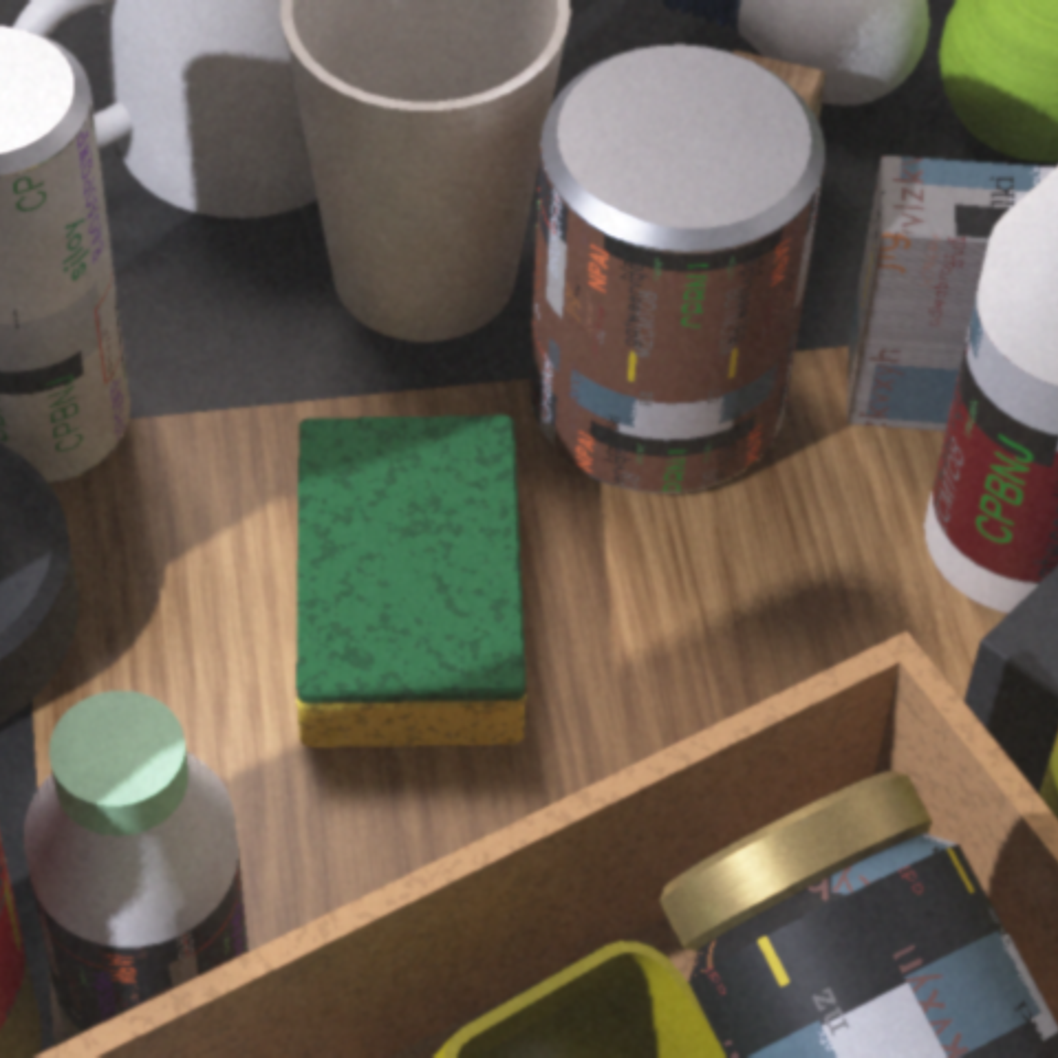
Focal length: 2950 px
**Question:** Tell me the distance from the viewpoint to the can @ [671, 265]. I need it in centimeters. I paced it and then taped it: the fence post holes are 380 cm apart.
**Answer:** 75.4

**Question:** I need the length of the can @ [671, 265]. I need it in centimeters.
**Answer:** 12.6

